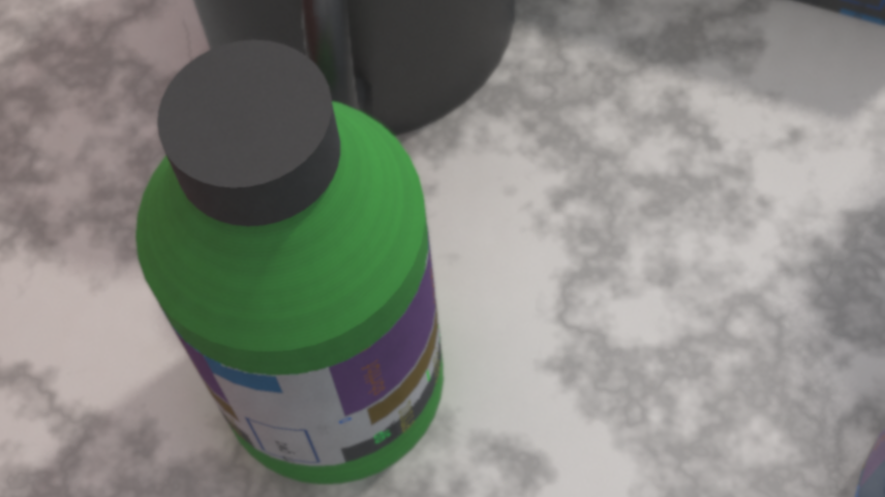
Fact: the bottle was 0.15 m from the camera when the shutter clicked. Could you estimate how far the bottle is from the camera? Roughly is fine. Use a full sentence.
The bottle has a depth from the camera of 0.15 m.
